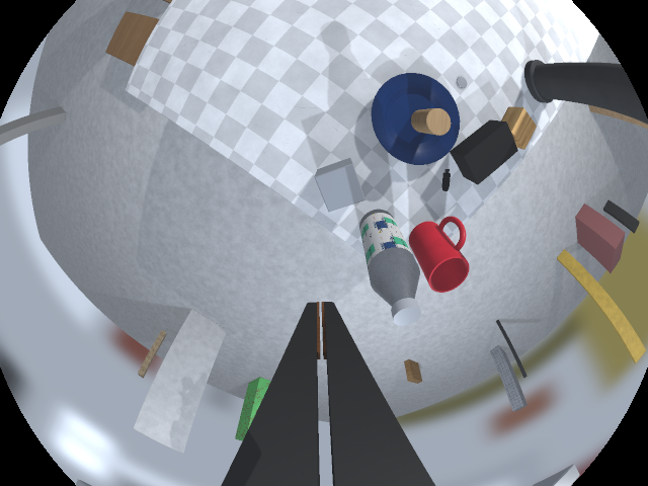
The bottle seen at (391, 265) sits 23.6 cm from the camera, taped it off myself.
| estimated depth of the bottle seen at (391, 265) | 23.6 cm |
